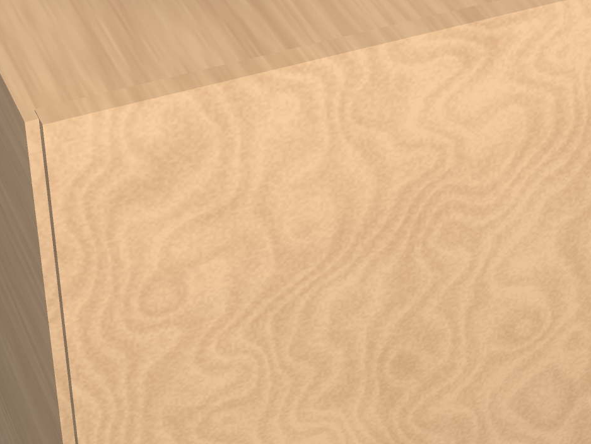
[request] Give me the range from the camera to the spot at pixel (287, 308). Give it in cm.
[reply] 50.6
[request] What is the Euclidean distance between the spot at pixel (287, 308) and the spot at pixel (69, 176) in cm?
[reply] 8.6
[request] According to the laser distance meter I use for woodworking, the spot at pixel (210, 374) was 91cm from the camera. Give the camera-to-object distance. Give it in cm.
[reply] 91
